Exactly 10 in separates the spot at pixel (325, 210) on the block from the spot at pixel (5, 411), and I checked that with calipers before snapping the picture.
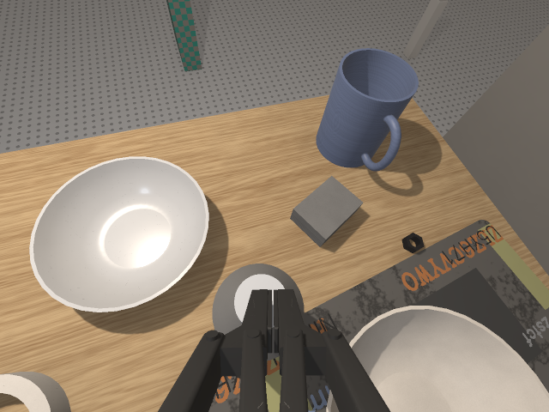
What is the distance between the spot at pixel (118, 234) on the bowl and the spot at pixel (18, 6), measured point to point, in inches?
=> Straight line: 70.9 in.
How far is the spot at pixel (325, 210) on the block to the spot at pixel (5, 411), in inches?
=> The stated value is 10 in.
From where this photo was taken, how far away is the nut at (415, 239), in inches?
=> It's 9.6 in away.
